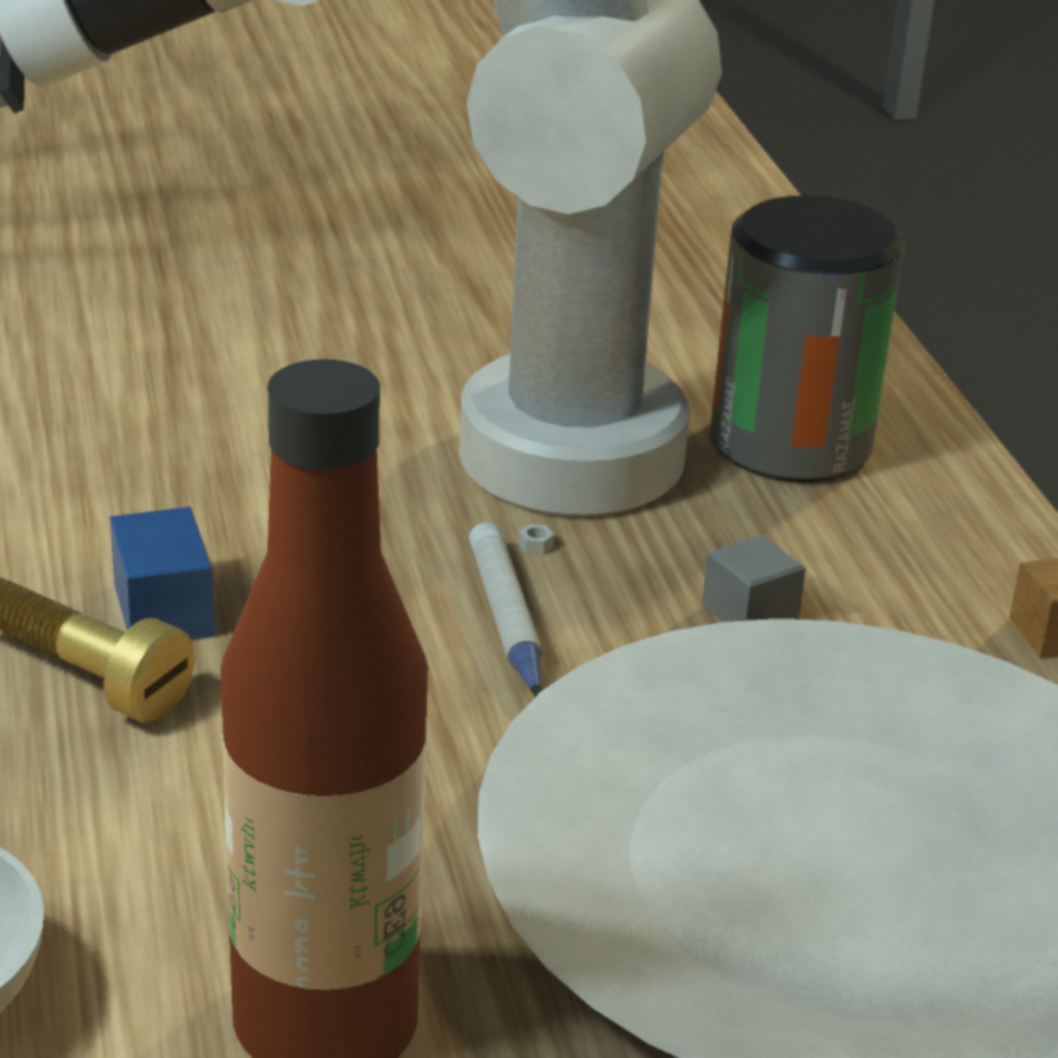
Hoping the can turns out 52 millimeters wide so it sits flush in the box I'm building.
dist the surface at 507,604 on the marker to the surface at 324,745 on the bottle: 280 millimeters
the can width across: 72 millimeters
